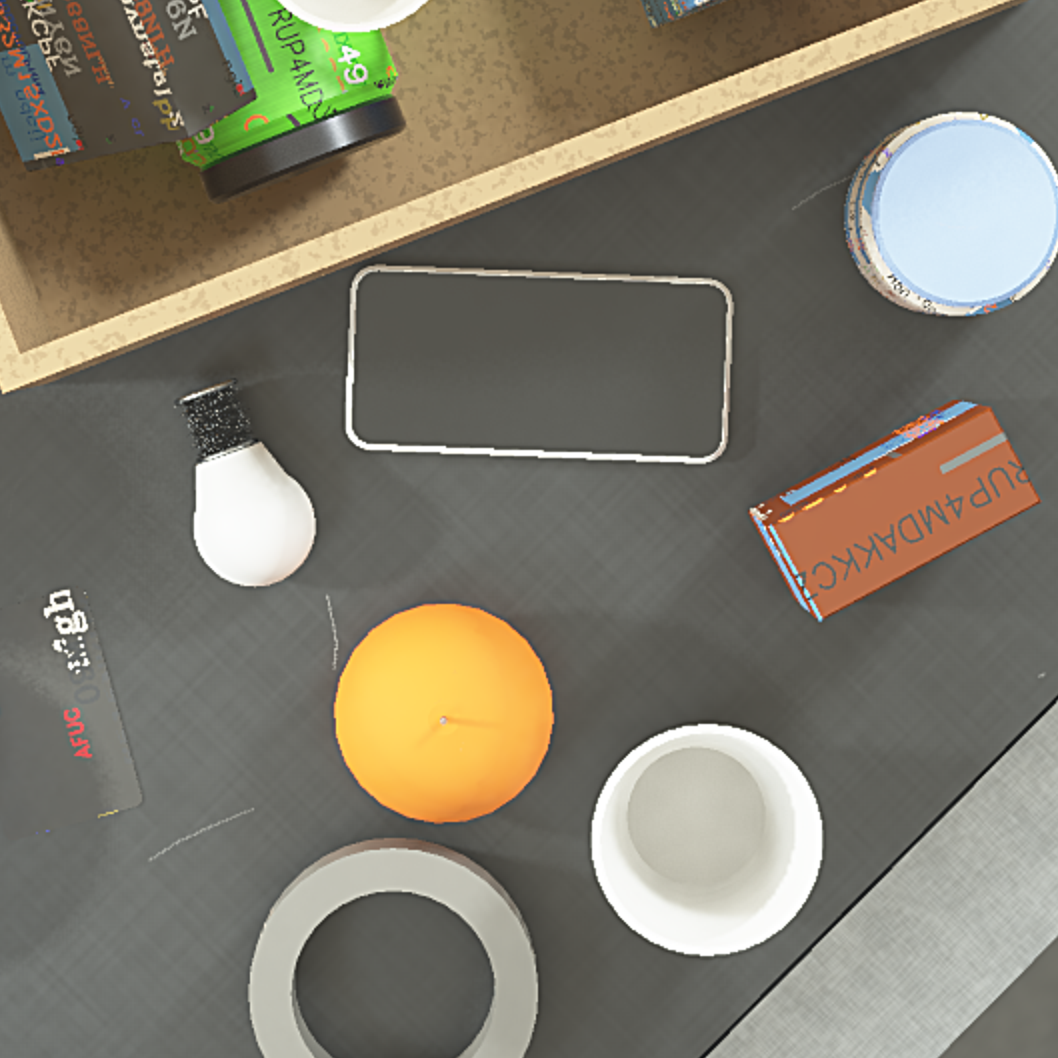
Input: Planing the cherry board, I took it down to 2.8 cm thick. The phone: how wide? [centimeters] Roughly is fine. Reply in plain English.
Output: 7 cm, roughly.
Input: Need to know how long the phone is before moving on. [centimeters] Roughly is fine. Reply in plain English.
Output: I'd say 14 cm.
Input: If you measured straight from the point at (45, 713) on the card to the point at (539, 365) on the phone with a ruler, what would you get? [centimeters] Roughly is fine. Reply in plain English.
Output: Just about 23 cm.
